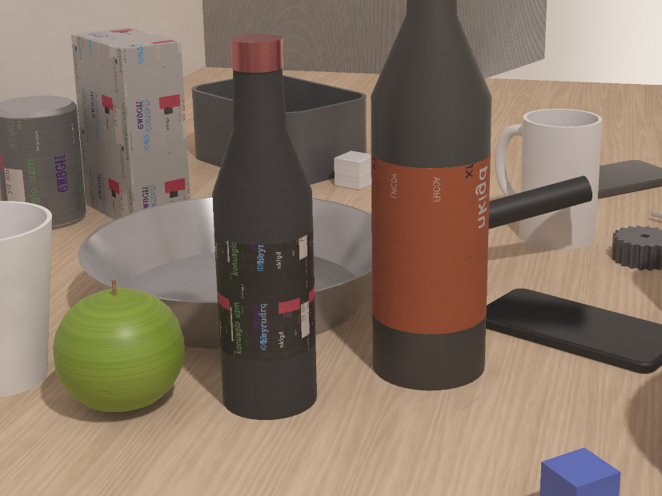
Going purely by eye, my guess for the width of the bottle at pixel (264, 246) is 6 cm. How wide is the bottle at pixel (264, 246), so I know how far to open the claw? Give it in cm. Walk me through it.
Depth ≈ 69.6 cm
Opposite edges: (213, 229), (312, 224)
Size in the image = √((312 - 213)² + (229 - 224)²) = 99 px
Focal length ≈ 1160 px
Actual size = depth × size in the image / focal length = 69.6 × 99 / 1160 = 5.9 cm
